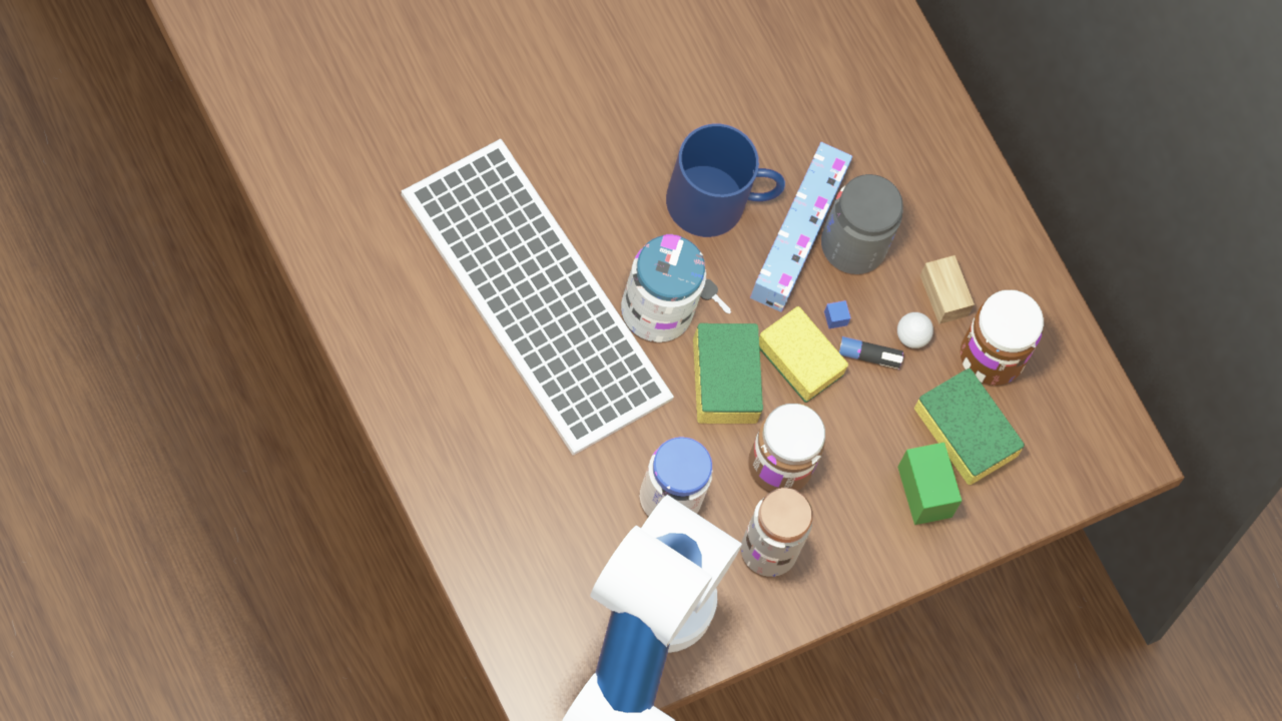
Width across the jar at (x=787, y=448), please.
7 centimetres.
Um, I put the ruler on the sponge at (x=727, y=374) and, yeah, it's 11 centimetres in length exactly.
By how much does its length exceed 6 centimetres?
5 centimetres.
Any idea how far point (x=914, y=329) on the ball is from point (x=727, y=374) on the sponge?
22 centimetres.
